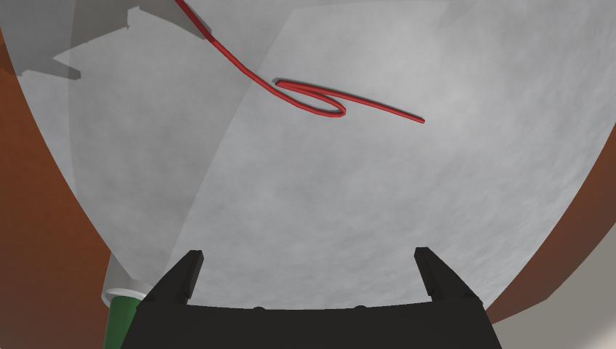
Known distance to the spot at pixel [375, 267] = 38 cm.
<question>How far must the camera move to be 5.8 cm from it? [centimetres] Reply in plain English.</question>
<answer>Going by the figure you gave, it's 32.2 cm.</answer>
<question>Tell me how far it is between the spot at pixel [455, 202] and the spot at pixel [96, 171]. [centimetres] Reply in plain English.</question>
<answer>Measured in 3D, the distance from the spot at pixel [455, 202] to the spot at pixel [96, 171] is 35.1 cm.</answer>
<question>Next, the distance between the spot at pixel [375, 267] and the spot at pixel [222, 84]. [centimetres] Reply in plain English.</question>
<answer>The distance from the spot at pixel [375, 267] to the spot at pixel [222, 84] is 29.1 cm.</answer>
